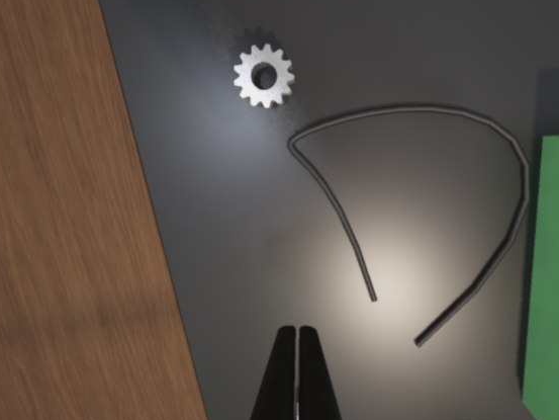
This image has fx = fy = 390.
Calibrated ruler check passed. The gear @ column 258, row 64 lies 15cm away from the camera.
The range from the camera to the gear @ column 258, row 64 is 15cm.
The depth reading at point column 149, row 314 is 89cm.
